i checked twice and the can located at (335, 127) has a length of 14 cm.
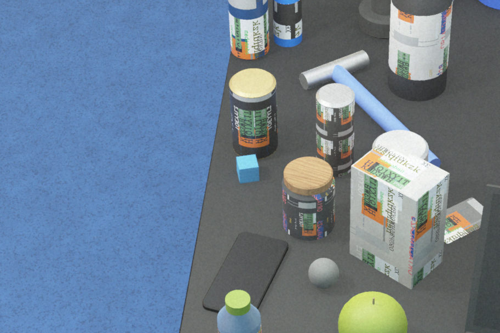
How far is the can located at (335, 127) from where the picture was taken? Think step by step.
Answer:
Real size ~ 14.0 cm (from the question)
Endpoints: (335, 83), (335, 177)
Size in pixels = 177 - 83 = 94 px
Focal length ~ 1330 px
Distance = focal length * real size / size in pixels = 1330 * 14.0 / 94 = 198.1 cm
